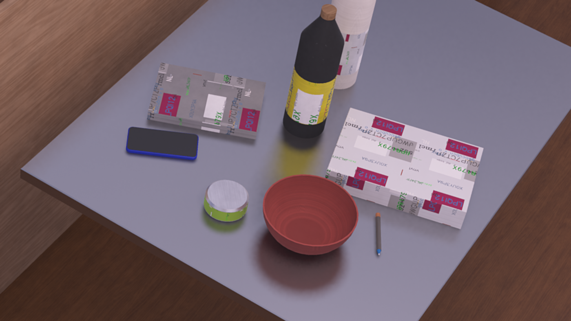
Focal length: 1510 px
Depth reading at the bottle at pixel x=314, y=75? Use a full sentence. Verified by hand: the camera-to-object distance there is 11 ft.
Seen from the camera, the bottle at pixel x=314, y=75 lies at a depth of 11 ft.

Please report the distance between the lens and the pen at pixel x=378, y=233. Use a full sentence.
Along the camera's viewing axis, the pen at pixel x=378, y=233 is 10.8 ft out.

